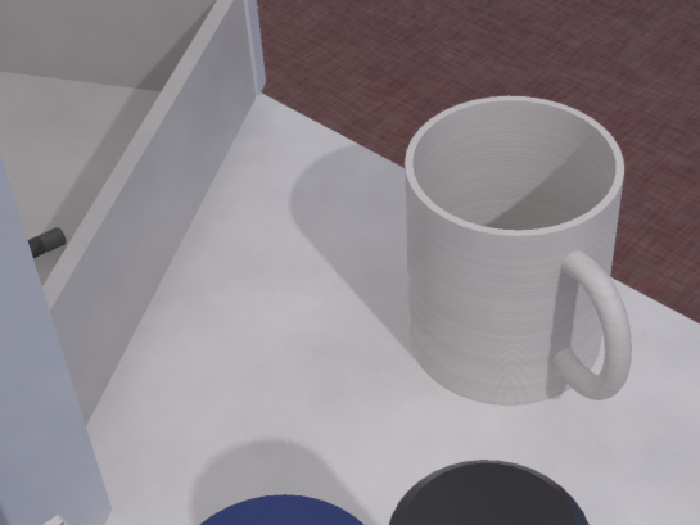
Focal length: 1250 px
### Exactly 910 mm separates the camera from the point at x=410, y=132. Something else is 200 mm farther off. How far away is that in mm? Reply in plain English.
That would be 1110 mm.

